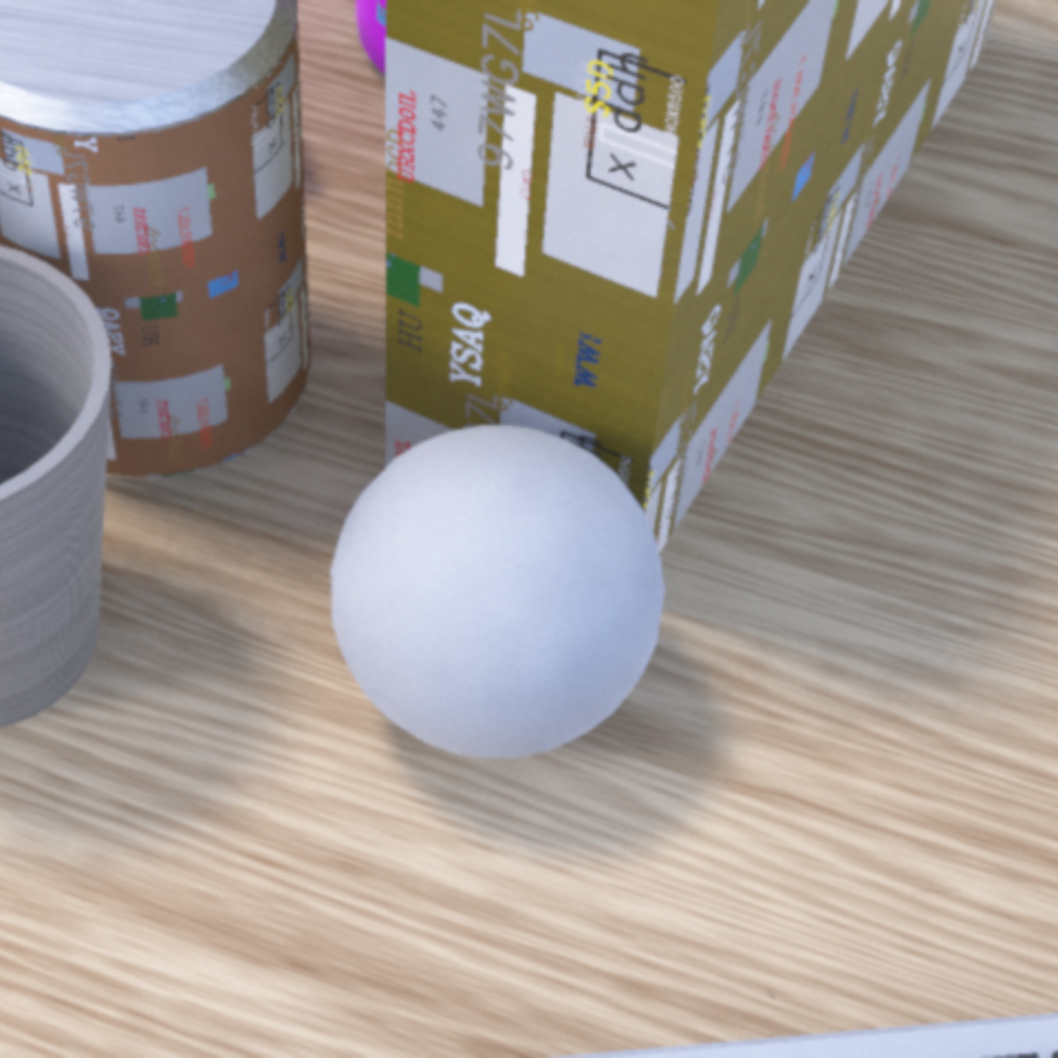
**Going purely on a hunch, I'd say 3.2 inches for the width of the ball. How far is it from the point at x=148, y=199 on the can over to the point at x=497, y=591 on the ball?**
Roughly 4.1 inches.

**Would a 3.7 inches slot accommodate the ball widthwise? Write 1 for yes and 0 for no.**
1

